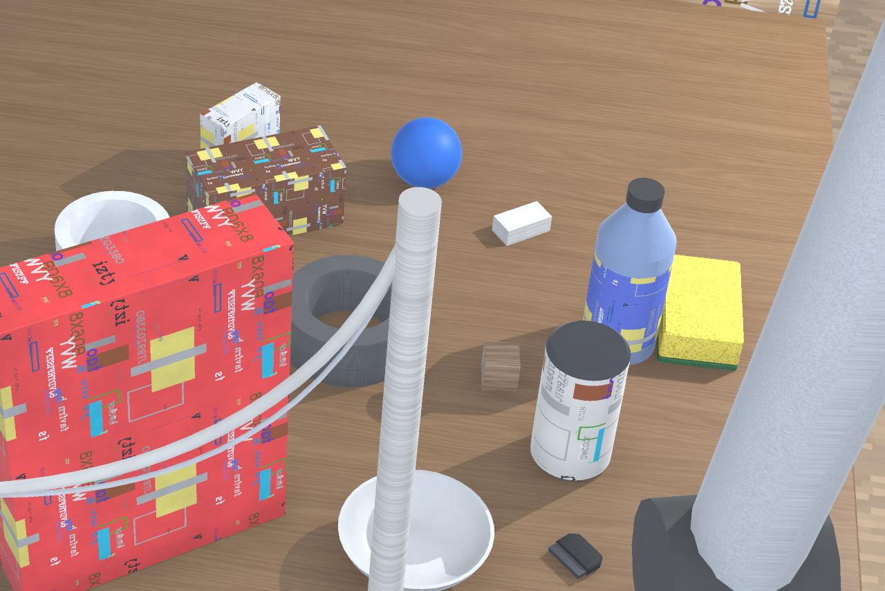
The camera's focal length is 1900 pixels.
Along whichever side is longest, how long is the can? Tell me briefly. around 0.13m
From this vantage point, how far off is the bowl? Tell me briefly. Maybe 1.47m.
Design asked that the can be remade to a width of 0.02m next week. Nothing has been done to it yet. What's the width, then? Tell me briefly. Looks like 0.06m.
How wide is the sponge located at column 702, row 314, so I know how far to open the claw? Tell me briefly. Close to 0.07m.
